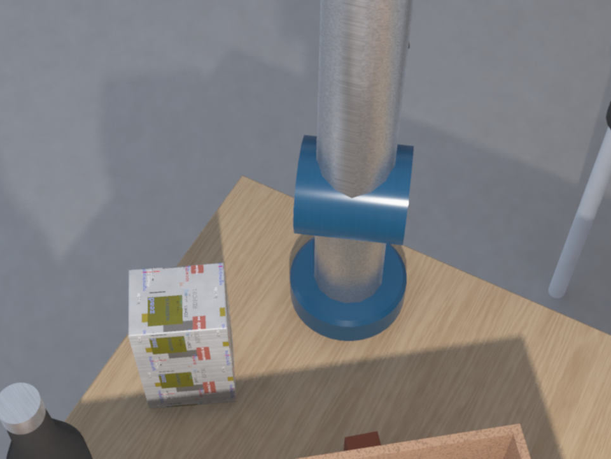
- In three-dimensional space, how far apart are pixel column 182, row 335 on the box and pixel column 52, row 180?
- From pixel column 182, row 335 on the box to pixel column 52, row 180 it is 116.5cm.
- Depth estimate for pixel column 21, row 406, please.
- The range from the camera to pixel column 21, row 406 is 67.7cm.
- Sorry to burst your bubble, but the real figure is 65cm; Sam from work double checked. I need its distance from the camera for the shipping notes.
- The depth of pixel column 21, row 406 is 65cm.
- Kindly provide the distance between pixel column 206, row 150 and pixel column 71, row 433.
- Straight-line distance, pixel column 206, row 150 to pixel column 71, row 433: 119.2cm.
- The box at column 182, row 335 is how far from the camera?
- Relative to the camera, the box at column 182, row 335 sits at a depth of 78.9cm.
